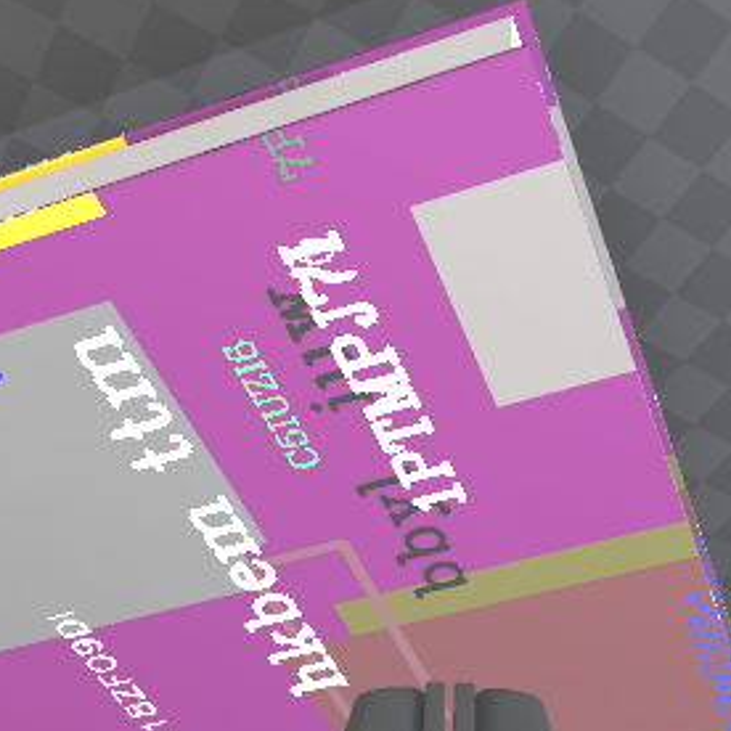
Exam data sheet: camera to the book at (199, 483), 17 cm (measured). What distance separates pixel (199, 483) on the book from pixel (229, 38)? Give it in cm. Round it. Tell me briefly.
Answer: Straight line: 6 cm.
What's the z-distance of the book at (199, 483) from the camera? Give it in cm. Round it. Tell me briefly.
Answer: 17 cm.
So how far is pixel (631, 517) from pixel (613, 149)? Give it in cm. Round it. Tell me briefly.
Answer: Straight line: 5 cm.
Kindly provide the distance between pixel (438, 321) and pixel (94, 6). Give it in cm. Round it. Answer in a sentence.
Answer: I get 6 cm.
